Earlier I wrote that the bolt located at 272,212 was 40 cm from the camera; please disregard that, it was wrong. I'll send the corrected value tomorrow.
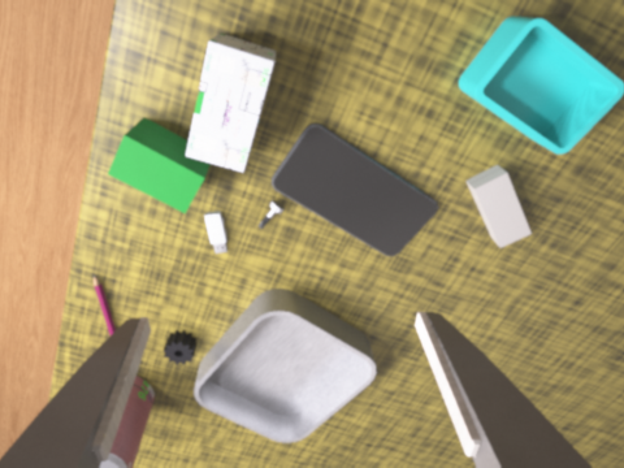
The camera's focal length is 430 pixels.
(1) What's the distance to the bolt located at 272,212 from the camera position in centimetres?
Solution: 40.9
